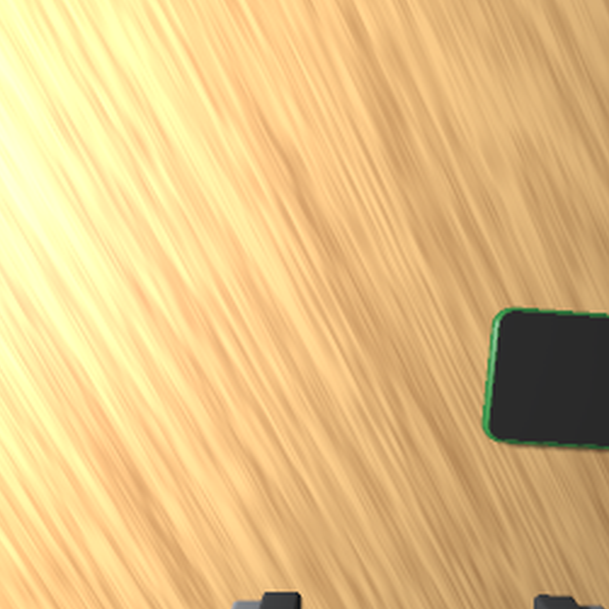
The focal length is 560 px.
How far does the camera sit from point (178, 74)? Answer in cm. Its depth is about 31.5 cm.
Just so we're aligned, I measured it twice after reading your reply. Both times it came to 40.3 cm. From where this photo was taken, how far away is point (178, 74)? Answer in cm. That's 40.3 cm.
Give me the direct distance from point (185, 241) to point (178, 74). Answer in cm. Straight line: 10.6 cm.
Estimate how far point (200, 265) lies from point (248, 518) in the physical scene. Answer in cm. 18 cm
